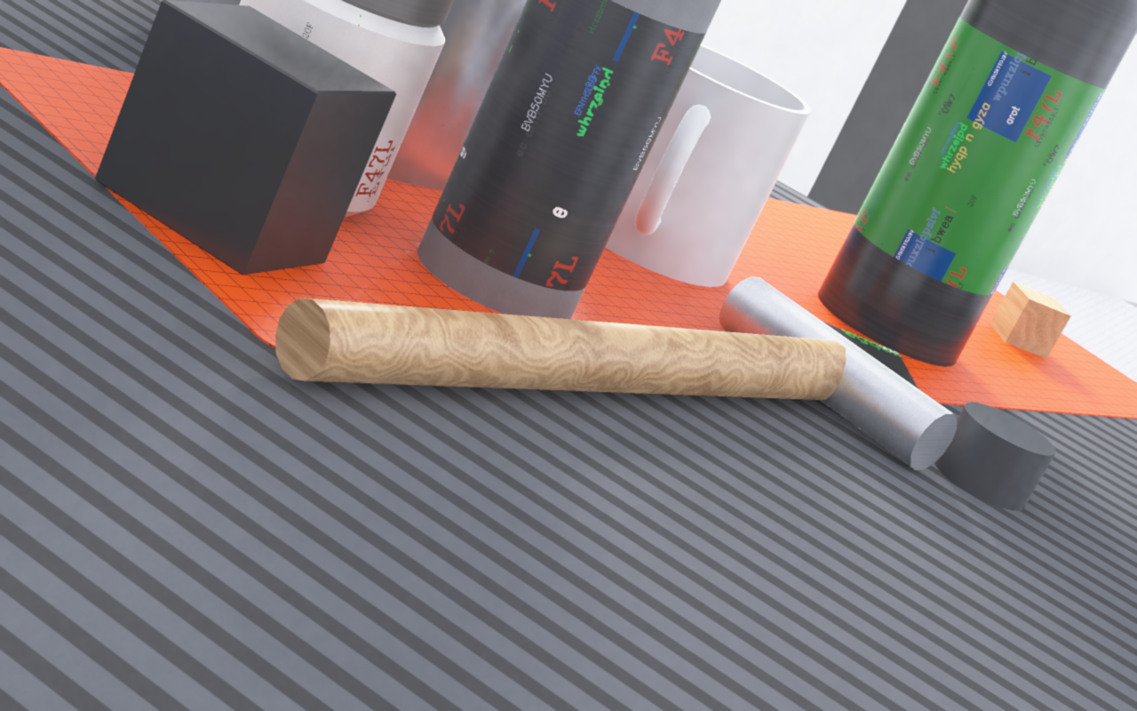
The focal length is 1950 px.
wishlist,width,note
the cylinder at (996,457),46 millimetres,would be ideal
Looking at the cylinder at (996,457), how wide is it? around 38 millimetres
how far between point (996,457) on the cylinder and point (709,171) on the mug around 182 millimetres
